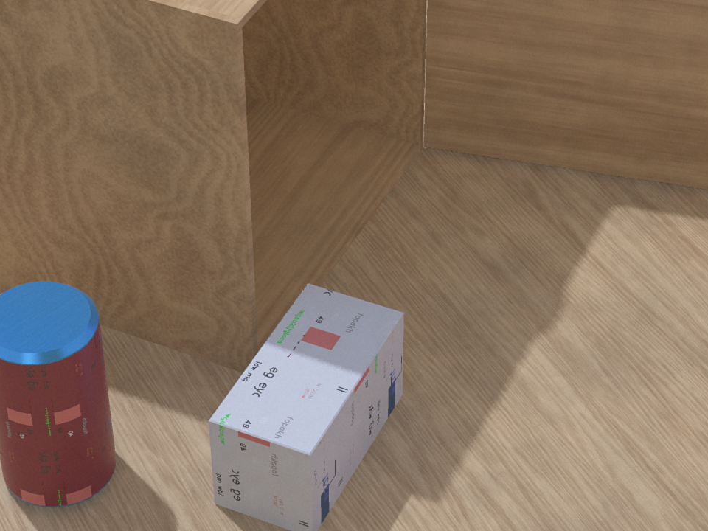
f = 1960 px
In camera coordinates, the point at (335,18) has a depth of 1.335 meters.
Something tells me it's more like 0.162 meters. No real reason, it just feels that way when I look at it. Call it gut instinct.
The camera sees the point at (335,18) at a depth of 1.335 meters.
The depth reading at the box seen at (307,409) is 1.086 meters.
